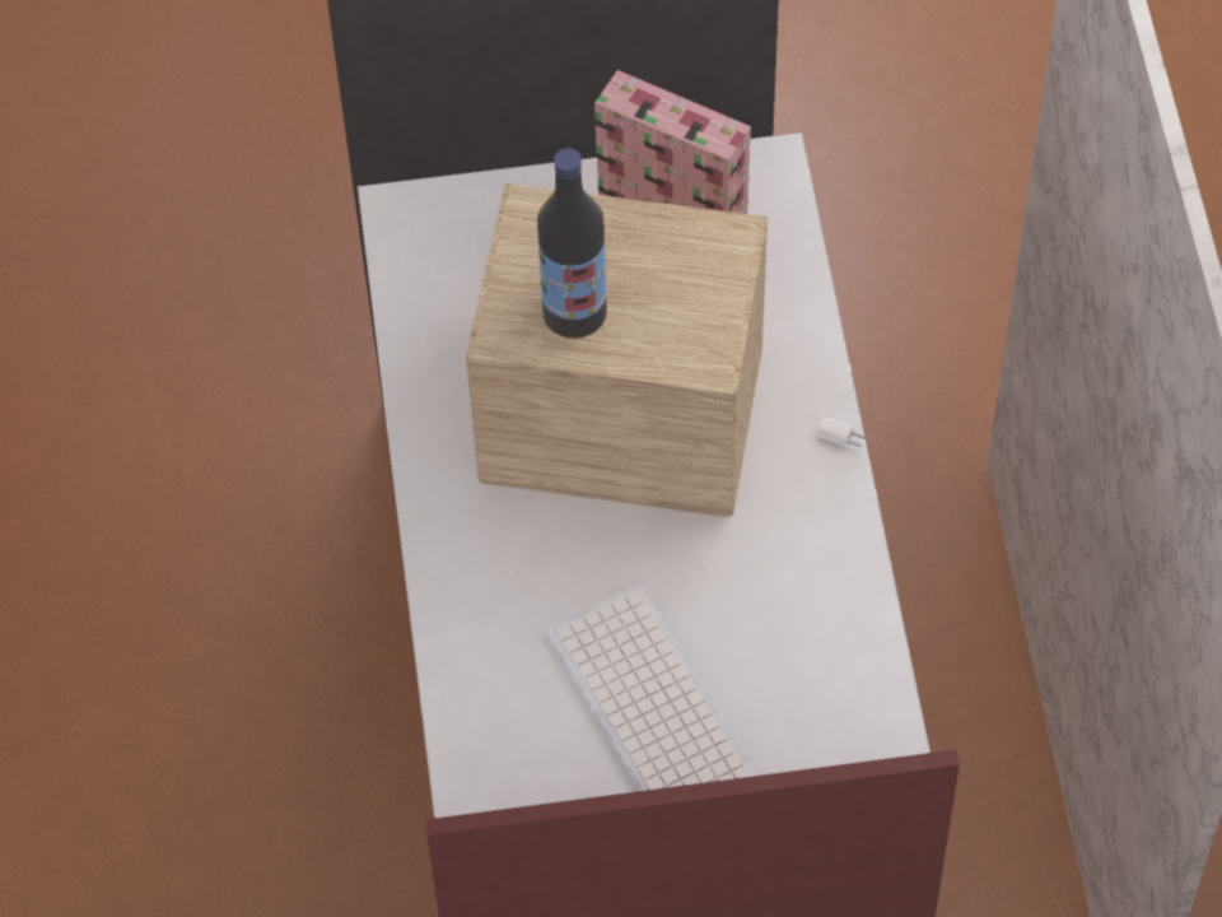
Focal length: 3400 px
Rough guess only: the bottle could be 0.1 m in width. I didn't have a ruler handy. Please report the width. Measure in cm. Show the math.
Depth ≈ 384.4 cm
Edges: (539, 245), (604, 242)
Span in the image = √((604 - 539)² + (245 - 242)²) = 65 px
Physical span = depth · span in the image / focal length = 384.4 · 65 / 3400 = 7.3 cm
